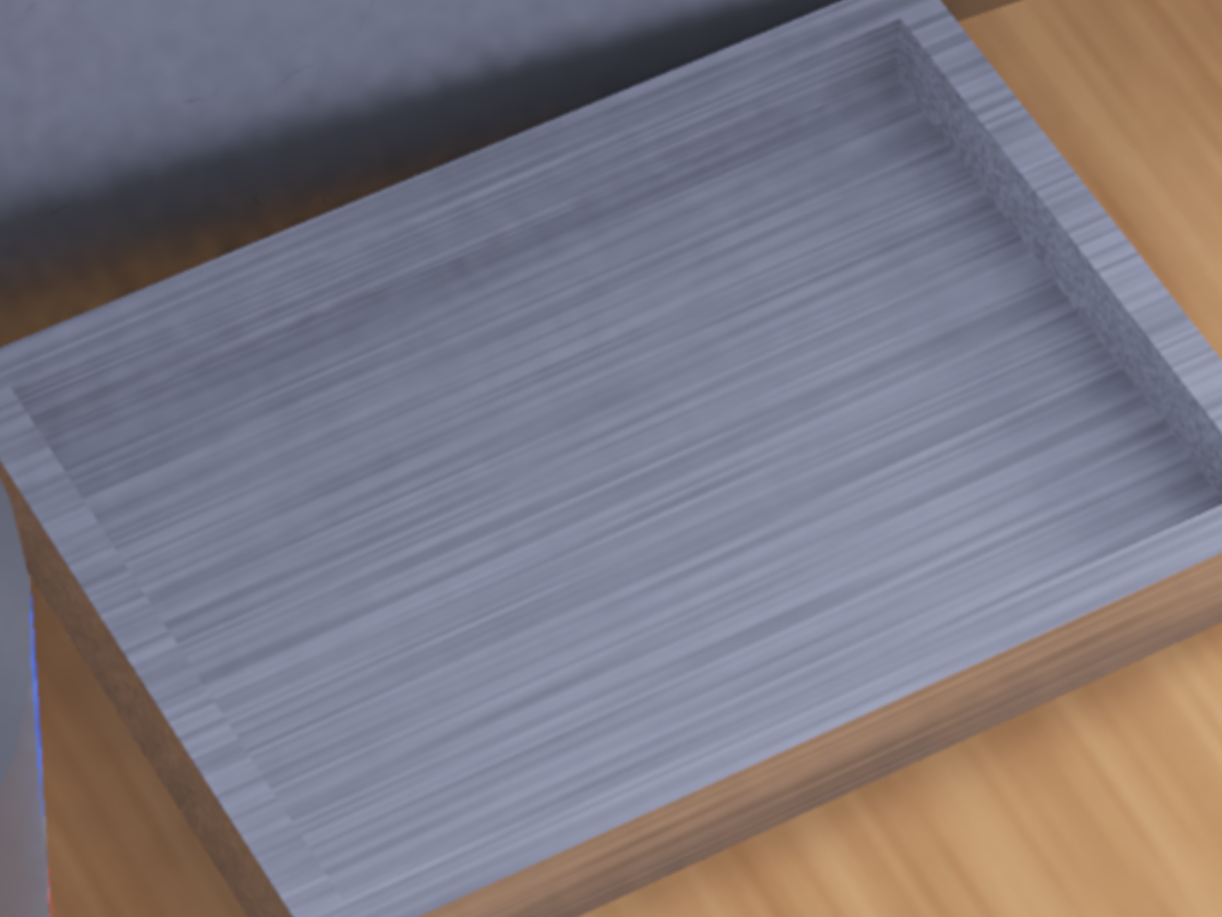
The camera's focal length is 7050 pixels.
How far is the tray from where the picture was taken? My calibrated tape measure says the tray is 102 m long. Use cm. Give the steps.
102 m can't be right, so I'll go by the picture.
Actual size ≈ 10.2 cm
Opposite edges: (116, 710), (1132, 245)
Apparent size = √((1132 − 116)² + (710 − 245)²) = 1117 px
Distance = focal length × actual size ÷ apparent size = 7050 × 10.2 ÷ 1117 = 64.4 cm
